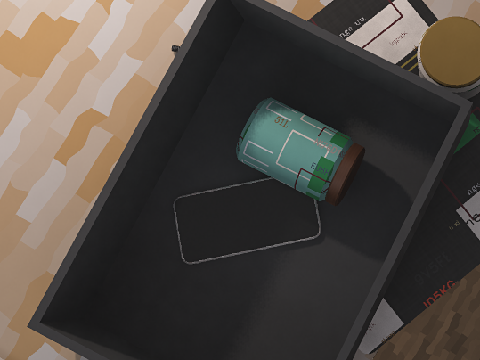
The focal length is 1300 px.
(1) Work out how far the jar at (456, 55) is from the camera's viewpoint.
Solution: Around 1.43 metres.
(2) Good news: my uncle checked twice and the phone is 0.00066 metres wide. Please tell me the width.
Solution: About 0.08 metres, going by the photo. Is 0.00066 metres a typo?
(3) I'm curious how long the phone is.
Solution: Maybe 0.16 metres.
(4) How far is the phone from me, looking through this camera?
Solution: Looks like 1.48 metres.
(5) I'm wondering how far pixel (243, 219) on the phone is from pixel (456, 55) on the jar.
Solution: Just about 0.31 metres.
